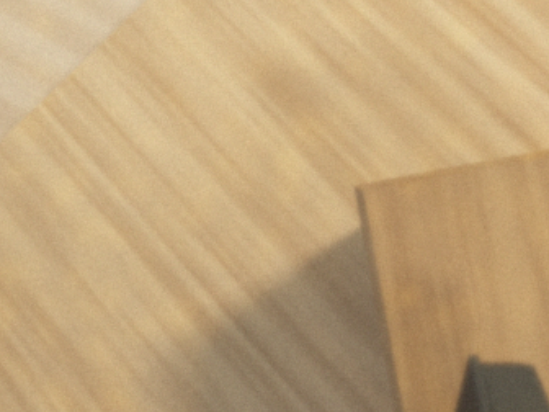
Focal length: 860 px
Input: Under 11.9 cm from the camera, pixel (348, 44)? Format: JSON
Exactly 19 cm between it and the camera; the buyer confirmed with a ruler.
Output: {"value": false}
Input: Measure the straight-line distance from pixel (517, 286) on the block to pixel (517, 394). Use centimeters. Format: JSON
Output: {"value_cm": 2.4}
